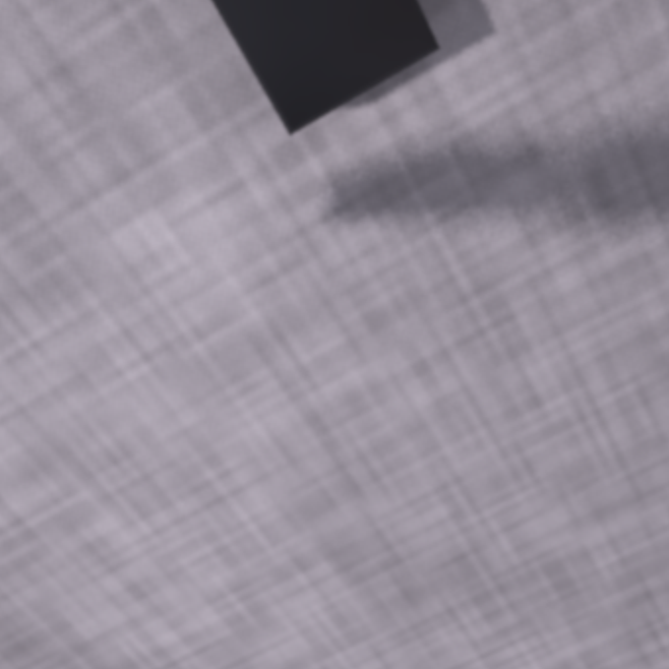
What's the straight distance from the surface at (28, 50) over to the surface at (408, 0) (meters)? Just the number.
0.1
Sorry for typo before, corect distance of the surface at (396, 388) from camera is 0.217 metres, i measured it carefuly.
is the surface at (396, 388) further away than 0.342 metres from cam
No
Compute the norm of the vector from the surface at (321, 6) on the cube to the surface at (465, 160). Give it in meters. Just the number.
0.07
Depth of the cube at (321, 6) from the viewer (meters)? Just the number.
0.131
